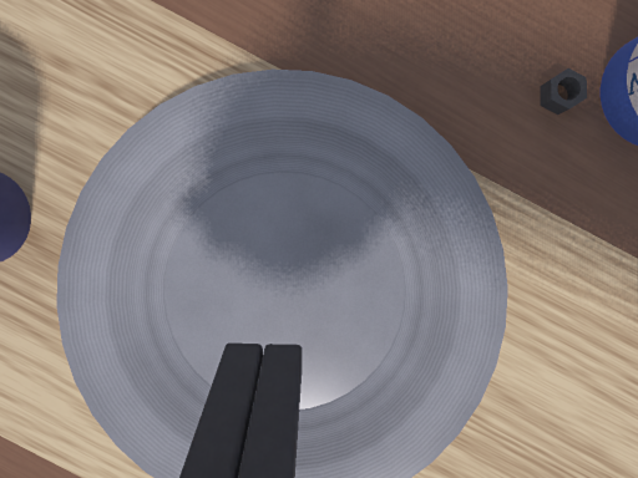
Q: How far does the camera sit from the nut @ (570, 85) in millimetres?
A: Looks like 167 millimetres.
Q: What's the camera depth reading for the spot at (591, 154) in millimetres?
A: 171 millimetres or so.
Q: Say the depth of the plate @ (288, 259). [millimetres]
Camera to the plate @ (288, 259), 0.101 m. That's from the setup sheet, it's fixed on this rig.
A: The answer is 101 millimetres.
